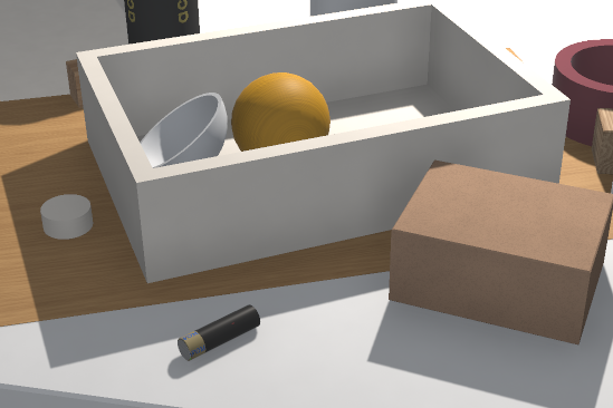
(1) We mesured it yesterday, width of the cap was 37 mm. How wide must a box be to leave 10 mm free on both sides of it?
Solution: 57 mm
